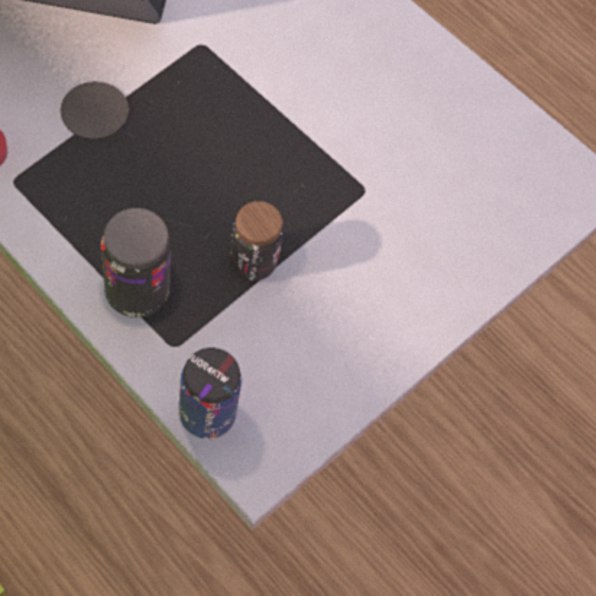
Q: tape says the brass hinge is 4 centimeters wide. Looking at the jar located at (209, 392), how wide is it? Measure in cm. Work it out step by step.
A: Depth ≈ 143.2 cm
Edge pixels: (179, 390), (238, 394)
Size in pixels = √((238 − 179)² + (394 − 390)²) = 59 px
Focal length ≈ 1280 px
True size = depth × size in pixels ÷ focal length = 143.2 × 59 ÷ 1280 = 6.6 cm
